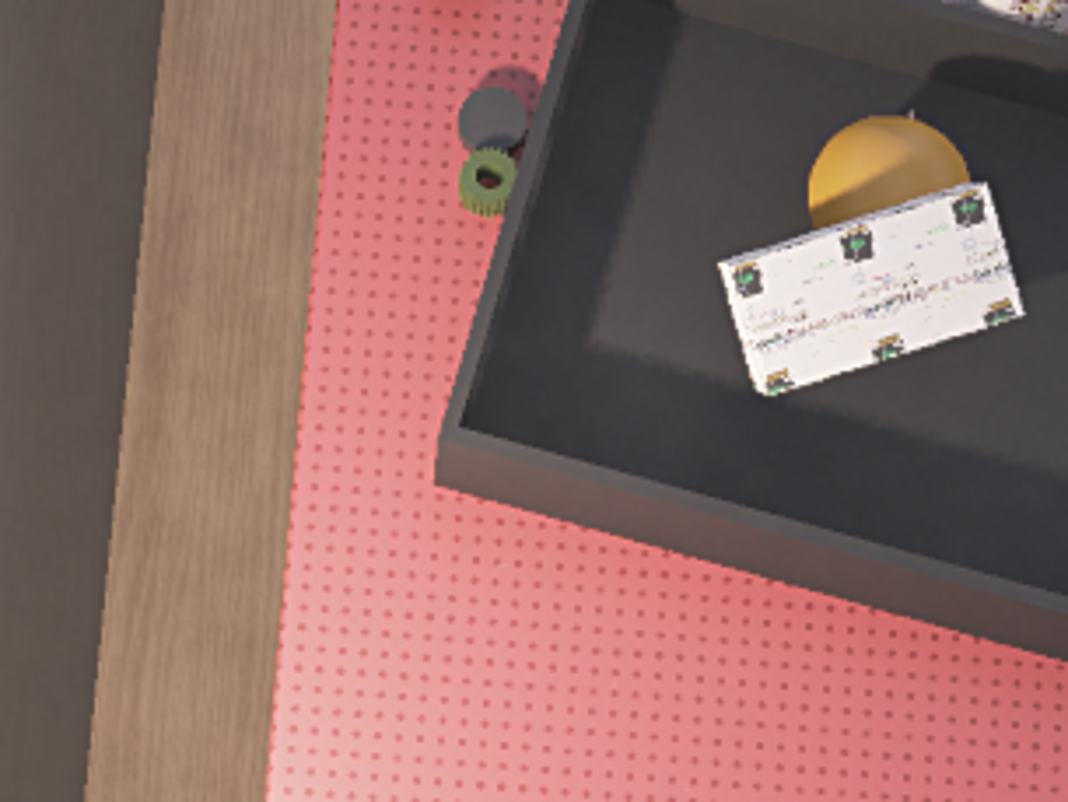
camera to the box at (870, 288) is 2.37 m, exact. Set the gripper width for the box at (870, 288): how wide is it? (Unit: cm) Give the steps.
Distance ≈ 237.0 cm (from the question)
Opposite edges: (851, 223), (893, 357)
Span in the image = √((893 - 851)² + (357 - 223)²) = 140 px
Focal length ≈ 3620 px
Real span = distance · span in the image / focal length = 237.0 · 140 / 3620 = 9.2 cm
